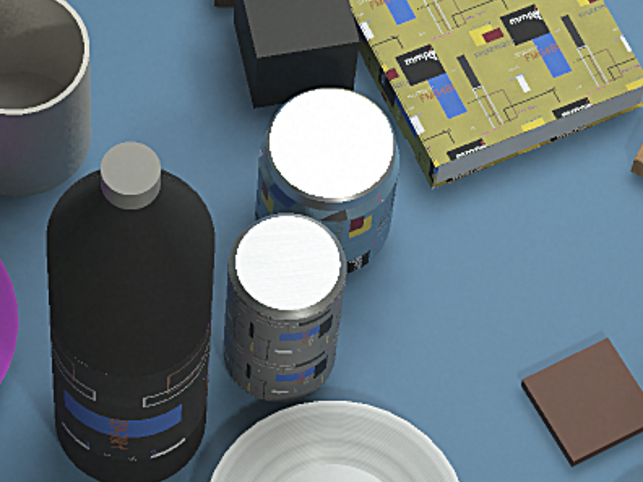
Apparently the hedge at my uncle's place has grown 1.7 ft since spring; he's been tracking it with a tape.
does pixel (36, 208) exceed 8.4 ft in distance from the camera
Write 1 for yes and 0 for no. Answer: 0
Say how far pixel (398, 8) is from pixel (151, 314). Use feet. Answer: About 1.3 ft.
